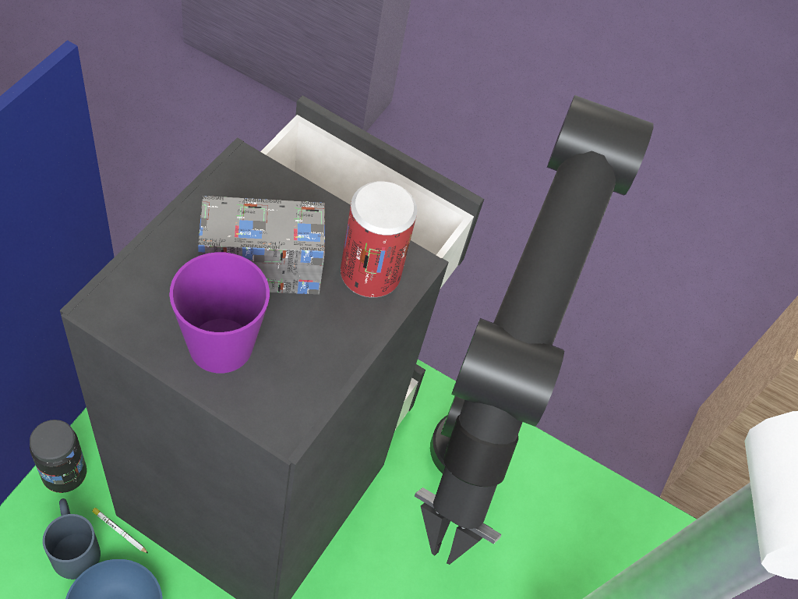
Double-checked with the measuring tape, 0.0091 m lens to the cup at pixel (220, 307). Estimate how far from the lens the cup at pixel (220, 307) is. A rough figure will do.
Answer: I think there's been a mix-up: it looks like 1.01 m, not 0.0091 m.
